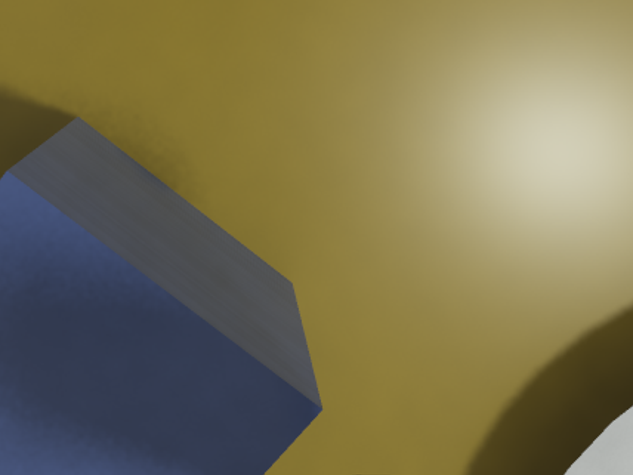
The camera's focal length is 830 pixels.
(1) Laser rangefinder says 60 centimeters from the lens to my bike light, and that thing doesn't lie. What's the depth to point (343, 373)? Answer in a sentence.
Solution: The camera is 19.3 centimeters from point (343, 373).
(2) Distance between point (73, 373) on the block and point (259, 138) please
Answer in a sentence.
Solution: My estimate is 7.2 centimeters.
